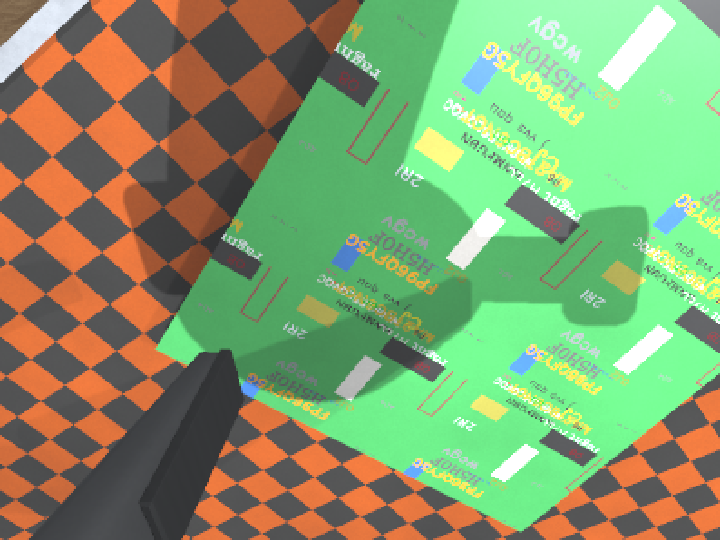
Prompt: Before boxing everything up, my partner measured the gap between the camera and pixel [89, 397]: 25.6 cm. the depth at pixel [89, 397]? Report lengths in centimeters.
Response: 25.6 centimetres

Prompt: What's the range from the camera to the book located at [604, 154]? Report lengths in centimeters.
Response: 16.1 centimetres

